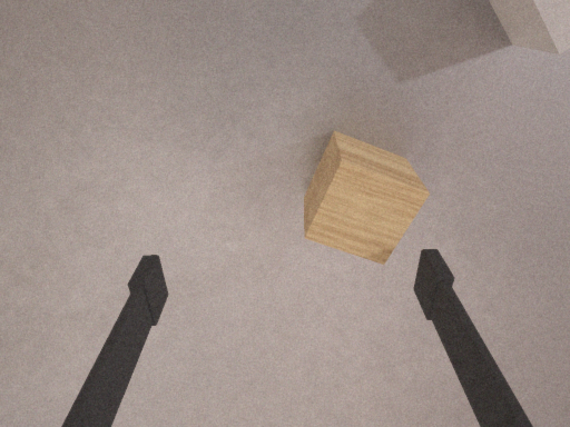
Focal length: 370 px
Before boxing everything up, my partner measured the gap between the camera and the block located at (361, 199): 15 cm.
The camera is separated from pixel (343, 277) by 22 cm.
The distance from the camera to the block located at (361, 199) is 15 cm.
